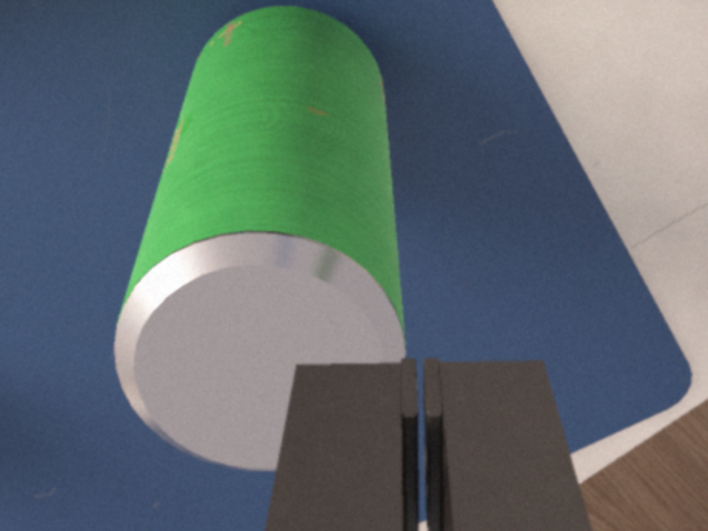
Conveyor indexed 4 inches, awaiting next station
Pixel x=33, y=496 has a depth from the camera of 15.8 inches.
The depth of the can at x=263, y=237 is 8 inches.
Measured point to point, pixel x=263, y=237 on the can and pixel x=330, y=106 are 2.6 inches apart.
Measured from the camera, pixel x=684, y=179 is 13.6 inches away.
